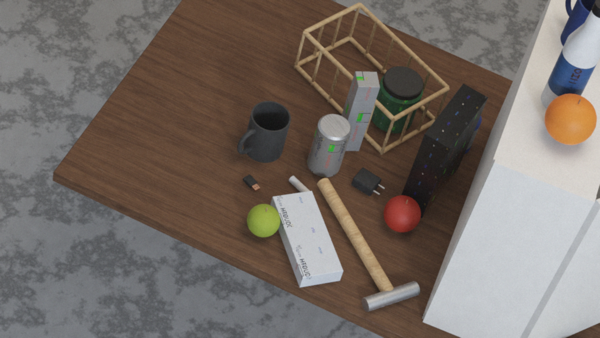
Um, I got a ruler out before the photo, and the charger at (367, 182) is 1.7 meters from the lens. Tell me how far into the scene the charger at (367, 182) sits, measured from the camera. 1.7 meters.
